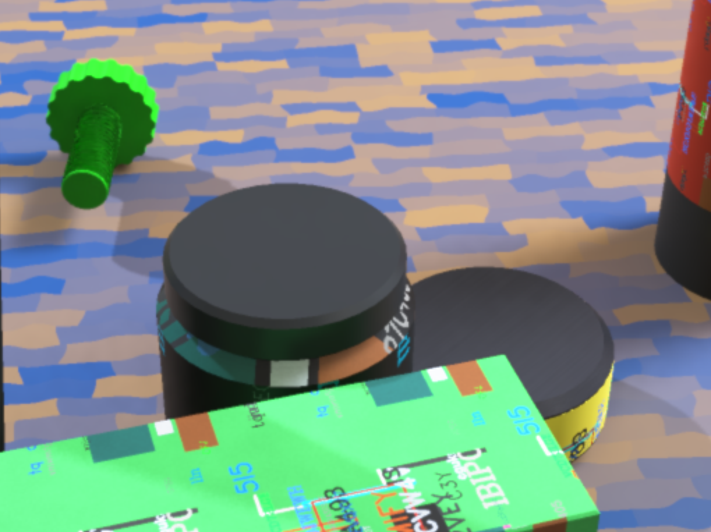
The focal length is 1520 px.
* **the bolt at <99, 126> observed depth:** 64.6 centimetres
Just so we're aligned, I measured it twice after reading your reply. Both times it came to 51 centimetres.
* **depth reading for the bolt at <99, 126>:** 51 centimetres
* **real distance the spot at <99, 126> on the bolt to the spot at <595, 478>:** 20.7 centimetres
